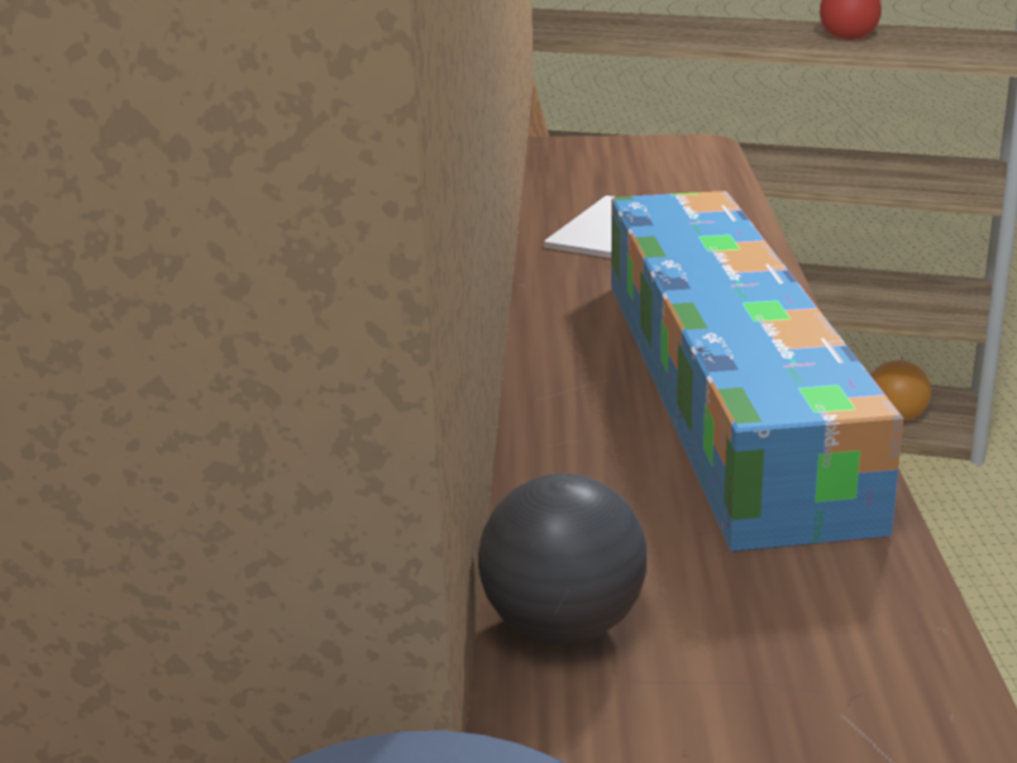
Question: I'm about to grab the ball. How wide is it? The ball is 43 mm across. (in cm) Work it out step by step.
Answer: Actual span = 4.3 cm (as stated)
There's nothing to calculate: the width is 4.3 cm.
